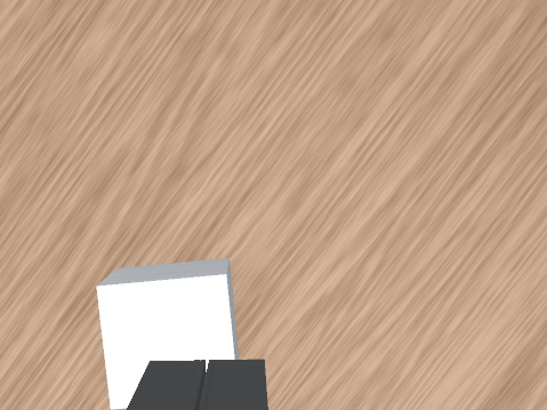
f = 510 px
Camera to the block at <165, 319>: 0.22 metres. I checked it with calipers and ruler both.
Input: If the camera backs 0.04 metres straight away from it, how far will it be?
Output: 0.26 metres
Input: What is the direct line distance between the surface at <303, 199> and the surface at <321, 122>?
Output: 0.039 metres
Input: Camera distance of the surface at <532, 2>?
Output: 0.25 metres
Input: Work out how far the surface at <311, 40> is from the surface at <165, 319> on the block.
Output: 0.148 metres
